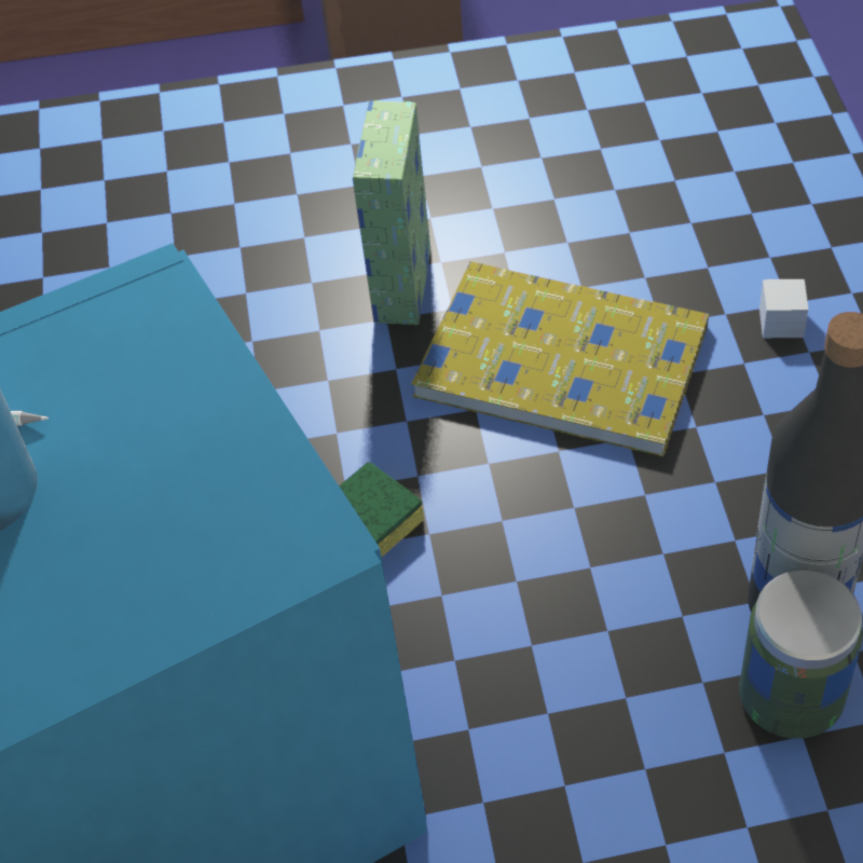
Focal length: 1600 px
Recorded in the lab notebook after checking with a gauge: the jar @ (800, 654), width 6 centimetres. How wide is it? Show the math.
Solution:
Physical size = 6.0 cm (from the question)
No estimate is needed, so the answer is 6.0 cm.
